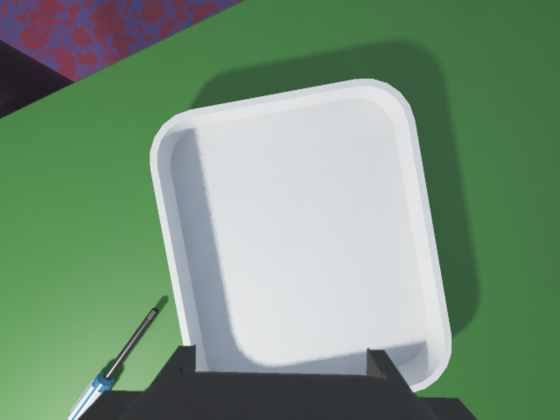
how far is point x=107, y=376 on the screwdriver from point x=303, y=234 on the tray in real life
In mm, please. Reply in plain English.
Taking depth into account, point x=303, y=234 on the tray and point x=107, y=376 on the screwdriver are 221 millimeters apart.

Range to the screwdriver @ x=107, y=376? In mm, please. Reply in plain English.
The screwdriver @ x=107, y=376 has a depth from the camera of 305 millimeters.

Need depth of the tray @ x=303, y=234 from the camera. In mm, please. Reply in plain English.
Along the camera's viewing axis, the tray @ x=303, y=234 is 309 millimeters out.

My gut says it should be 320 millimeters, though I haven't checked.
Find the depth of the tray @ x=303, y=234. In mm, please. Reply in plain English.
The distance between the lens and the tray @ x=303, y=234 is 309 millimeters.

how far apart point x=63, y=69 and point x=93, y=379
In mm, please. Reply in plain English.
In the real scene, point x=63, y=69 and point x=93, y=379 are separated by 1047 millimeters, point to point.

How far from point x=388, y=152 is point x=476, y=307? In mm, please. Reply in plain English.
Going straight from point x=476, y=307 to point x=388, y=152 covers 166 millimeters.

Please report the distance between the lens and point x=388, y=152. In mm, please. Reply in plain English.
The range from the camera to point x=388, y=152 is 306 millimeters.

